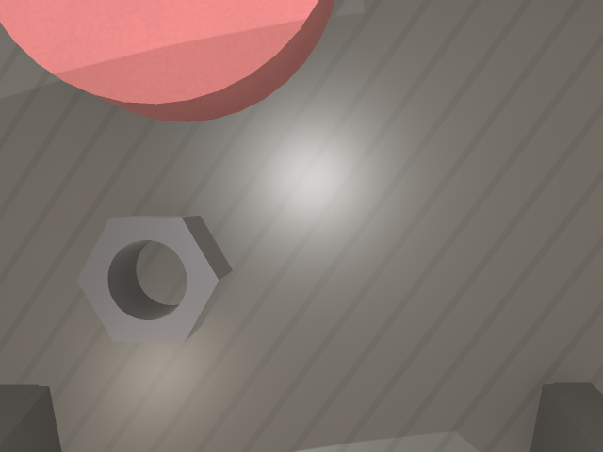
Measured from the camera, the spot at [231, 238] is 103 mm away.
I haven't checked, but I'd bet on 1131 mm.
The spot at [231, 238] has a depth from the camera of 103 mm.
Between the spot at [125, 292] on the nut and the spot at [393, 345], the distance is 61 mm.
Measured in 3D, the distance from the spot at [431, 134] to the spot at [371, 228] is 25 mm.
